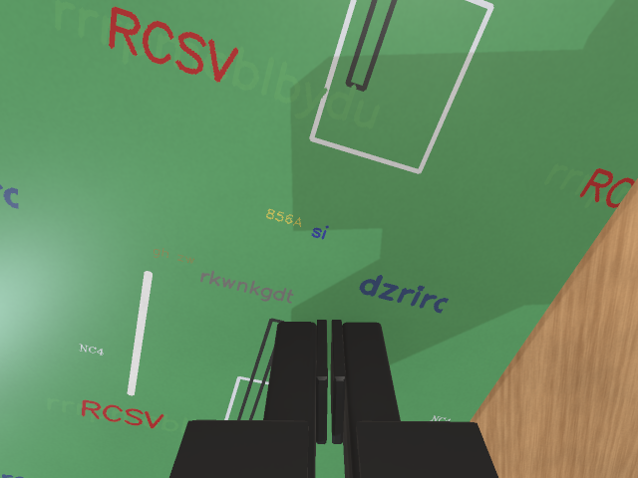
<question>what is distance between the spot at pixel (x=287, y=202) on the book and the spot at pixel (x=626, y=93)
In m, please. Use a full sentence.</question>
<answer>The direct distance between the spot at pixel (x=287, y=202) on the book and the spot at pixel (x=626, y=93) works out to 0.062 metres.</answer>
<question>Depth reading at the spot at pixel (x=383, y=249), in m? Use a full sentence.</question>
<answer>In camera coordinates, the spot at pixel (x=383, y=249) has a depth of 0.082 metres.</answer>
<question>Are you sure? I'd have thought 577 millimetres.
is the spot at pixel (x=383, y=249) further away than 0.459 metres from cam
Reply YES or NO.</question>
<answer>NO</answer>
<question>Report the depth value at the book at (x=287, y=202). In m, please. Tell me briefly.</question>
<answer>The book at (x=287, y=202) is at a depth of 0.077 metres.</answer>
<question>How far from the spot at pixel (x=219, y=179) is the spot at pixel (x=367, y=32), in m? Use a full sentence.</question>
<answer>A straight line from the spot at pixel (x=367, y=32) to the spot at pixel (x=219, y=179) would be 0.035 metres long.</answer>
